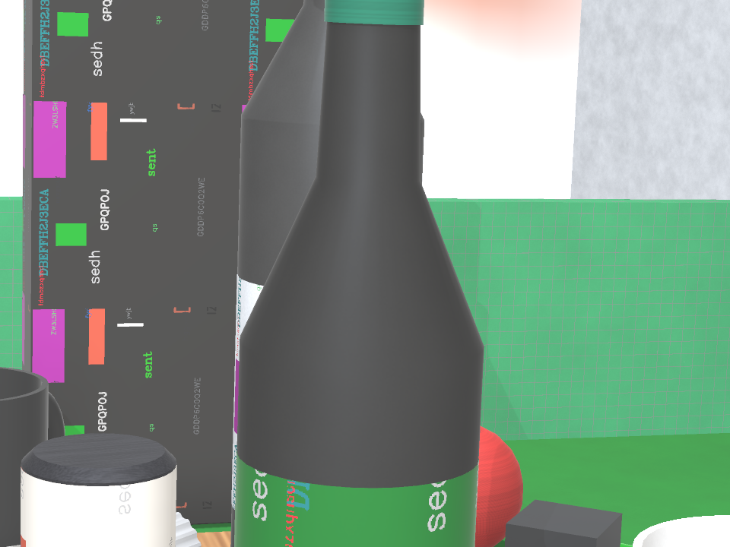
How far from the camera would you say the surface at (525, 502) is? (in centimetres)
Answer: 101cm
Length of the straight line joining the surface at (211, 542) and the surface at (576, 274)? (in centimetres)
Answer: 47.9cm
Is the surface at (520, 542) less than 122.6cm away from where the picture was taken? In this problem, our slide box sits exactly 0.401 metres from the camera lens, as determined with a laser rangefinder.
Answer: yes
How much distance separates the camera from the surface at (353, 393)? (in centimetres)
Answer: 49.8cm
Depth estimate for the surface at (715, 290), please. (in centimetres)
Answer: 133.5cm
